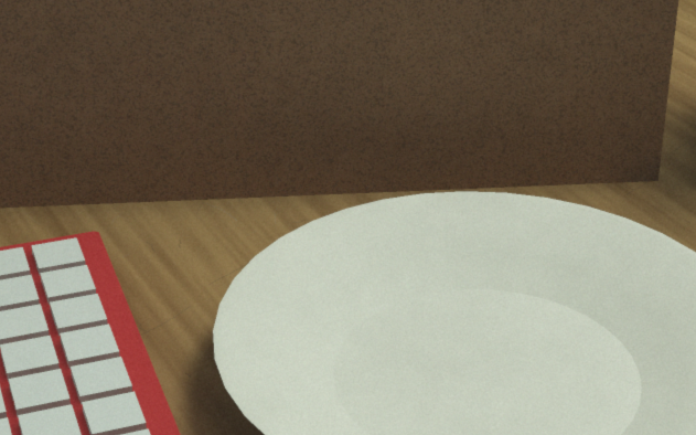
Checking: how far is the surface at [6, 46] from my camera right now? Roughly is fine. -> 56 centimeters
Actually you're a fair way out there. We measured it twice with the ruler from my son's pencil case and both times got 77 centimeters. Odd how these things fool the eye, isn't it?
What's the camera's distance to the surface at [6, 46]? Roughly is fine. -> 77 centimeters
